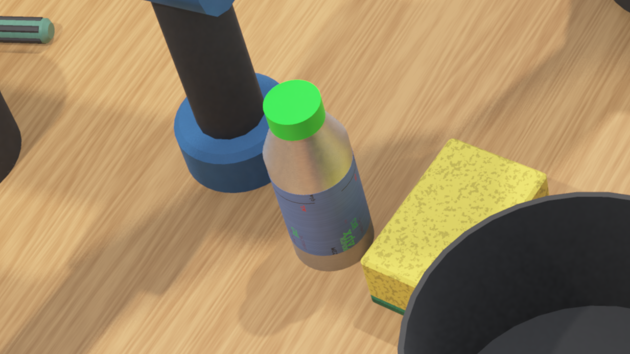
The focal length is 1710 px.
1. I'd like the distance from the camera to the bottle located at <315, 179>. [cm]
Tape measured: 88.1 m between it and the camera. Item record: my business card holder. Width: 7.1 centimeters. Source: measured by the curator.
That 88.1 m doesn't fit this picture. I'd estimate 88.1 centimeters.
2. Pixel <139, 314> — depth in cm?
About 95.1 centimeters
